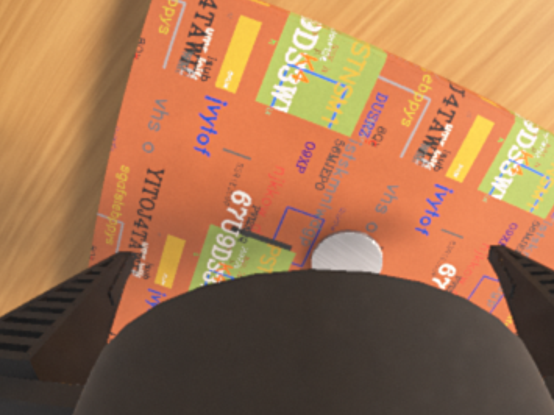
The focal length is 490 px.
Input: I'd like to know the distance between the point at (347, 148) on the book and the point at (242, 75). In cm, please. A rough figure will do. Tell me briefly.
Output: The distance is about 3 centimeters.
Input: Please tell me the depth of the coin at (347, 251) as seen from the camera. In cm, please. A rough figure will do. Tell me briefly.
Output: The camera is 14 centimeters from the coin at (347, 251).
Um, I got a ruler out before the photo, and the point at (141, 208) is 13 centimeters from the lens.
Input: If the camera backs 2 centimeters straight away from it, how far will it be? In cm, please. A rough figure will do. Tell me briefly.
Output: Going by the figure you gave, it's 15 centimeters.
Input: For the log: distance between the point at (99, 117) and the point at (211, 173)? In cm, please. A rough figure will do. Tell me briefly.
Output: 4 centimeters
